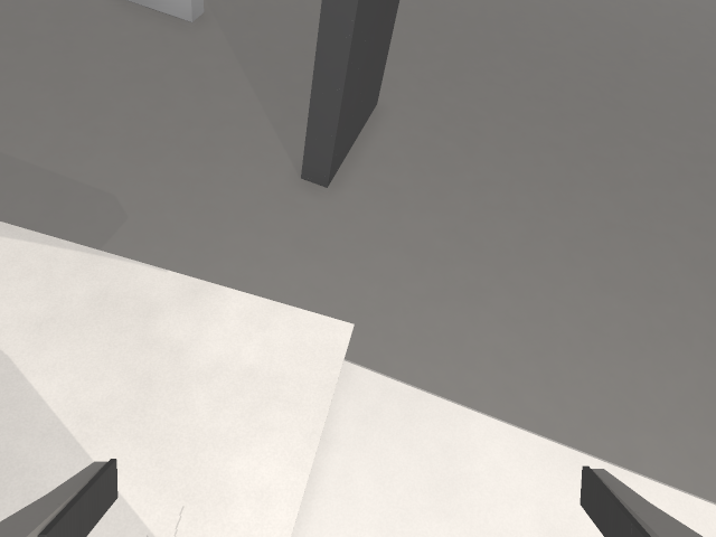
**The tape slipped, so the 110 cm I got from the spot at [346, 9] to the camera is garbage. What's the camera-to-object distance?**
around 109 cm

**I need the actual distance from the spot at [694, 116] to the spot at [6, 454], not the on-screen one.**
around 210 cm

